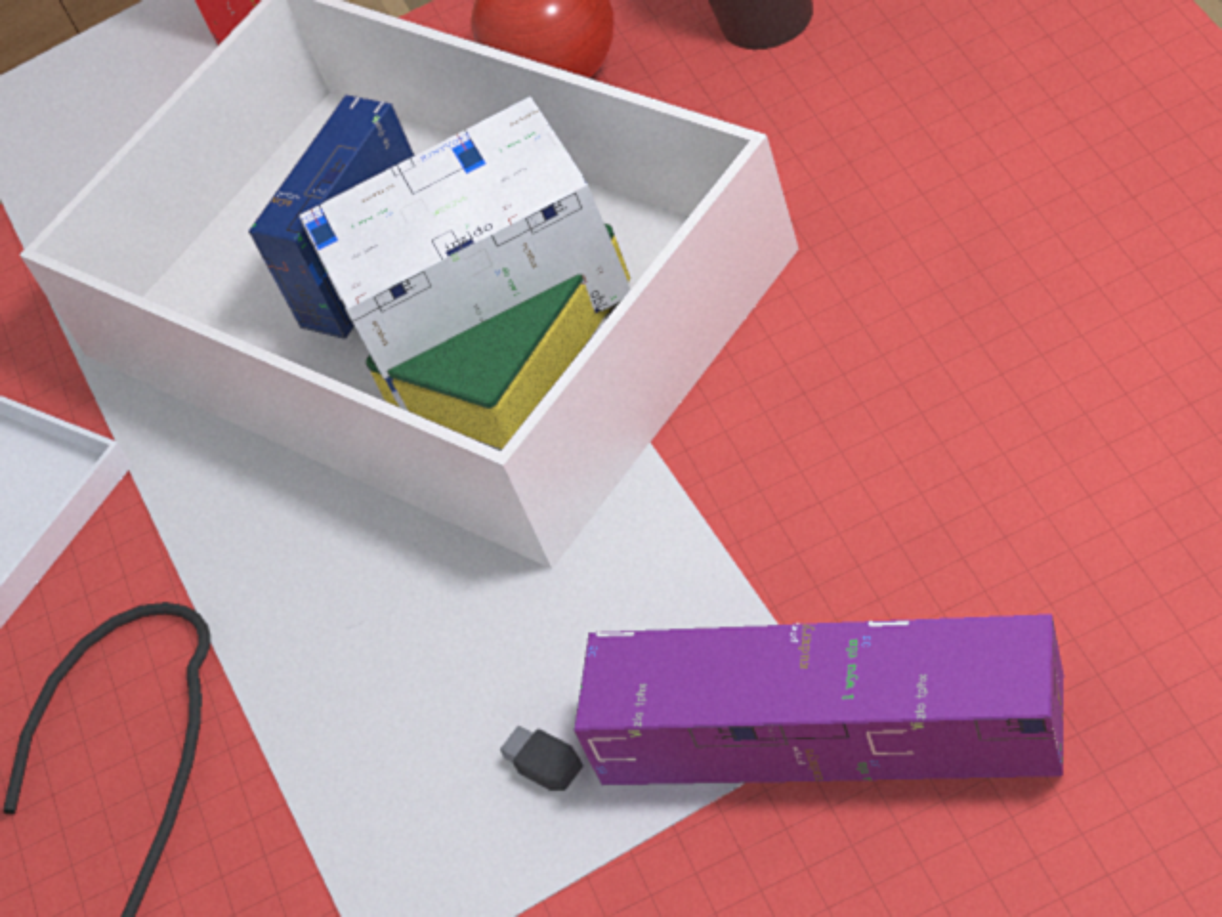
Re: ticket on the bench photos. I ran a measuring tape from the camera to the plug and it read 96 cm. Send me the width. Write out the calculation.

Depth ≈ 96.0 cm (your figure)
Edges: (530, 778), (553, 736)
Apparent span = √((553 - 530)² + (778 - 736)²) = 48 px
Focal length ≈ 2390 px
True span = depth · apparent span / focal length = 96.0 · 48 / 2390 = 1.9 cm
